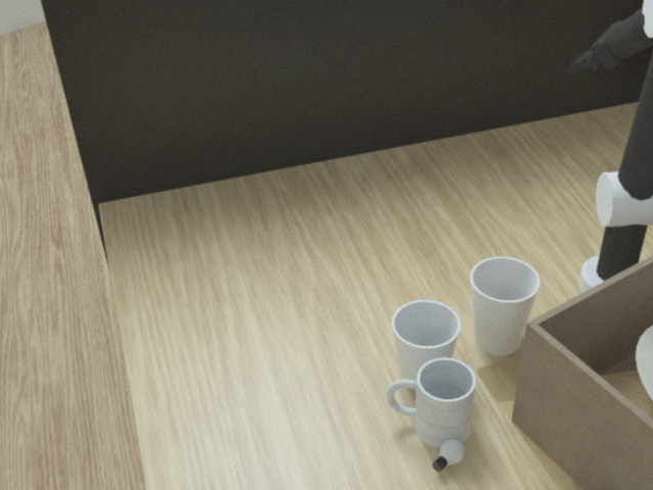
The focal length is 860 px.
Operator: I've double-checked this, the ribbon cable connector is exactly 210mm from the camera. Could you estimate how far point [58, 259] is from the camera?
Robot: Approx. 2561mm.
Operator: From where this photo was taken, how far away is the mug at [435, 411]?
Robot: Approx. 1005mm.
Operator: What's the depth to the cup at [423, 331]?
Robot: Approx. 1139mm.
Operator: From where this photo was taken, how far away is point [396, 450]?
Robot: Approx. 1043mm.
